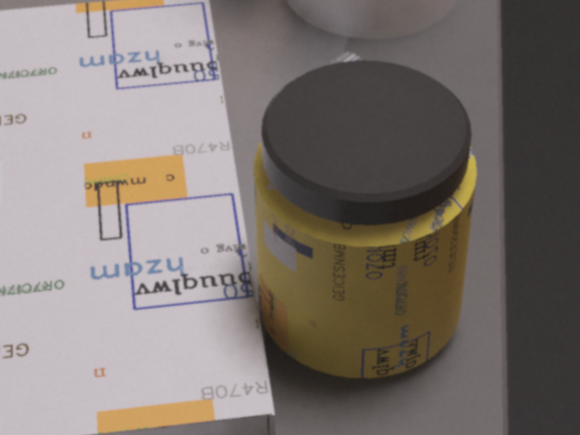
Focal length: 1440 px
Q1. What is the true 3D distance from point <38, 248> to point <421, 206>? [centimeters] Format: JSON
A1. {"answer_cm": 16.7}

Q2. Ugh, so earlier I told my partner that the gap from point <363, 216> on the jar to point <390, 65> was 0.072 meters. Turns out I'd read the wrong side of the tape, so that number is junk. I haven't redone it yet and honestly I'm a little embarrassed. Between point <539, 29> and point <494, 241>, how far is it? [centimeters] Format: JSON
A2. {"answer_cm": 127.5}

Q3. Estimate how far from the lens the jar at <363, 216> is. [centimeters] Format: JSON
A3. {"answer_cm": 47.7}

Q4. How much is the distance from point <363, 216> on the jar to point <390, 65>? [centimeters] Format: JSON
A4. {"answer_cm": 6.9}

